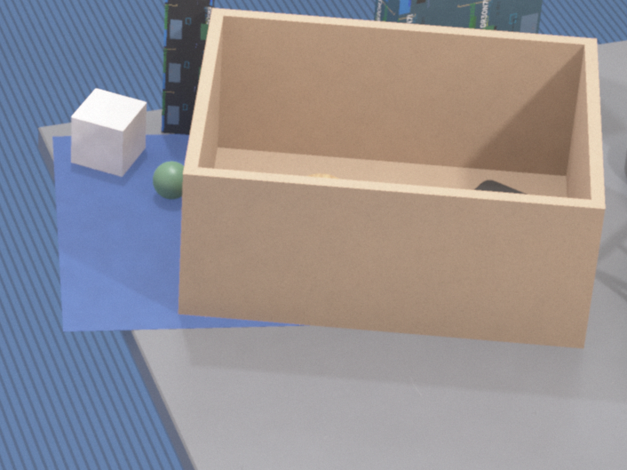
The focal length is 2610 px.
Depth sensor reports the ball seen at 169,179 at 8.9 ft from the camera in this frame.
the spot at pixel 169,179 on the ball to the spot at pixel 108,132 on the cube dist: 0.3 ft.
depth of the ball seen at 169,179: 8.9 ft.
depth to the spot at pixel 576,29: 14.9 ft.
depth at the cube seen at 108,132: 9 ft.
